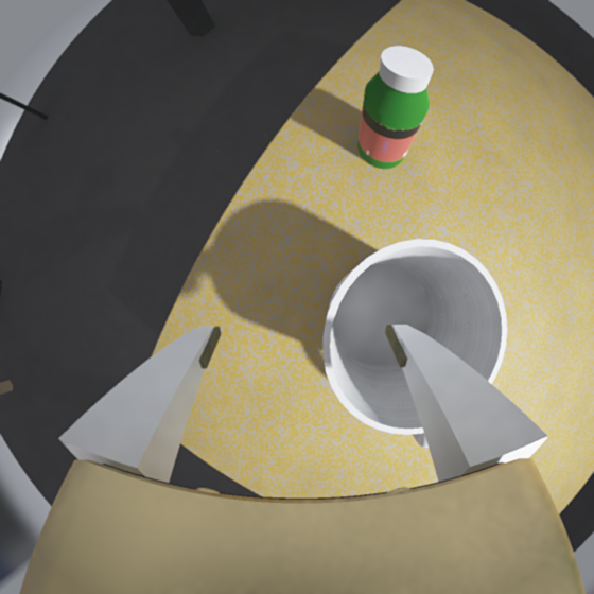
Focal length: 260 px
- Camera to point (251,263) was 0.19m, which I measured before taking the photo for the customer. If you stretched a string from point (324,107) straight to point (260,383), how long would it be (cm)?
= 22.6
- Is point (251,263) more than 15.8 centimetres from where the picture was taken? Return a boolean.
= true
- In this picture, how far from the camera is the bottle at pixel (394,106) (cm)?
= 10.3
